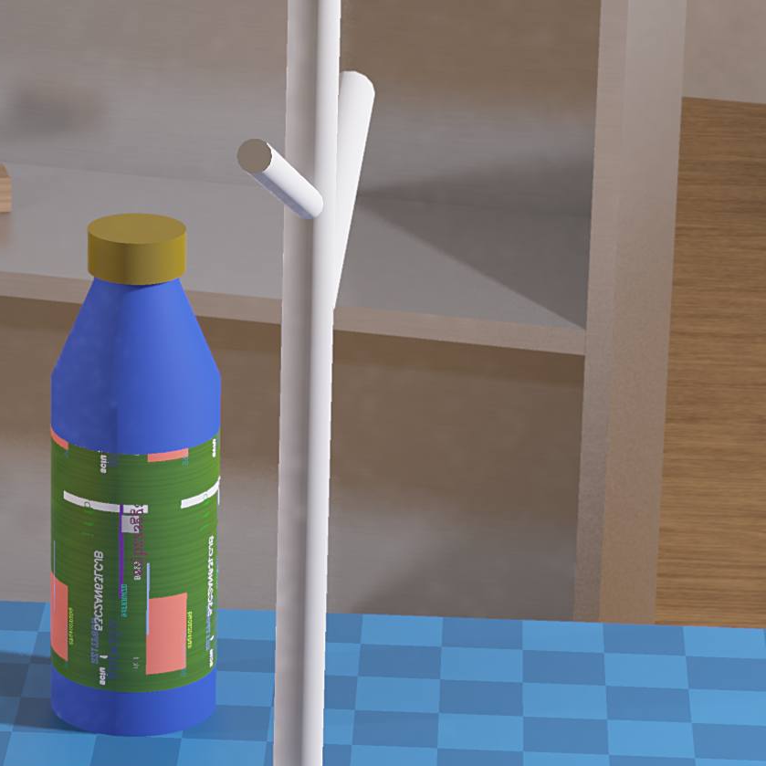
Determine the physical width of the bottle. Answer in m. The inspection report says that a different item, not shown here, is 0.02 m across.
0.05 m
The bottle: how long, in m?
0.16 m
